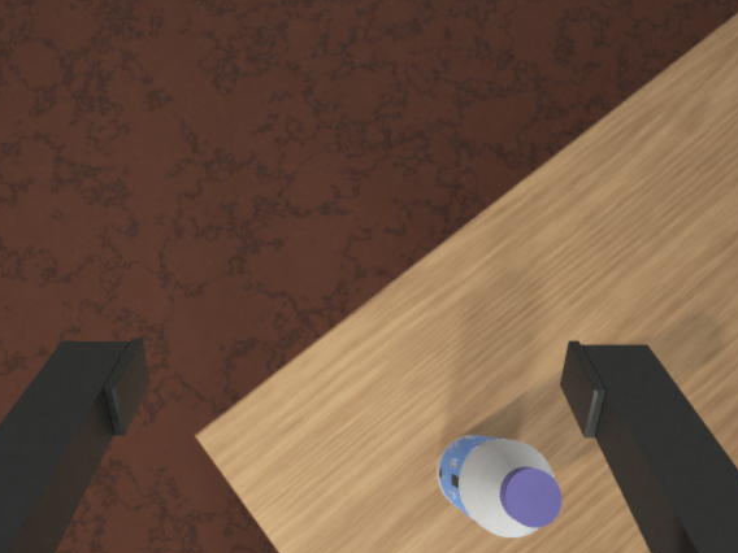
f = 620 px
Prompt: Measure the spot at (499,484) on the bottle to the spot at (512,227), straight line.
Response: Approximately 247 mm.

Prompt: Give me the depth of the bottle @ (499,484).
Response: Approximately 351 mm.

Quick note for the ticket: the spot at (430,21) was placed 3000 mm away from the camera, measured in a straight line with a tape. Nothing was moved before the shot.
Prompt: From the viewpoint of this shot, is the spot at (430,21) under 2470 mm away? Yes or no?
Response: No.

